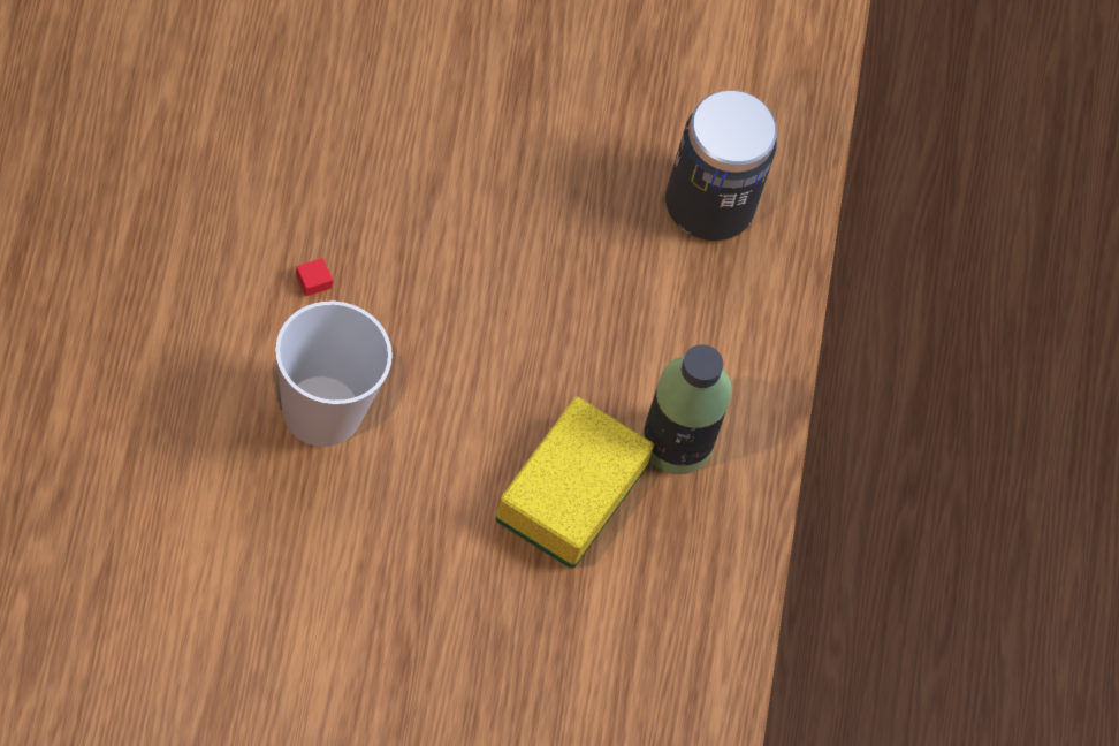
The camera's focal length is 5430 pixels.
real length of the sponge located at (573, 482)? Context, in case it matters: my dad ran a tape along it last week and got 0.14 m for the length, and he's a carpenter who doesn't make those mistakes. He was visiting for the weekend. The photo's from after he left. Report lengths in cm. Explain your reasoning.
Actual span ≈ 14.0 cm (given)
Answer: 14.0 cm
